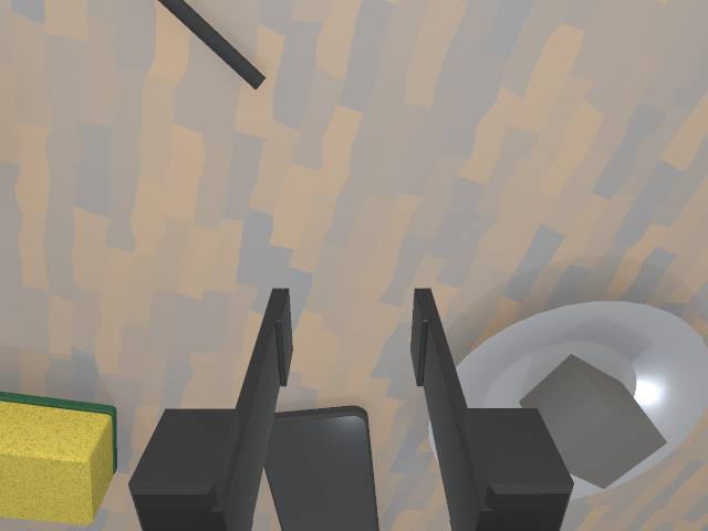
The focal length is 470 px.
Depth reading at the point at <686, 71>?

20.7 centimetres

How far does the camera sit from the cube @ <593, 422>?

24.6 centimetres

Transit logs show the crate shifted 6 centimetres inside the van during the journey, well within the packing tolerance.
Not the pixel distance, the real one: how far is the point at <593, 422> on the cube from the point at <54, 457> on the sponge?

28.7 centimetres

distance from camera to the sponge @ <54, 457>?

25.4 centimetres

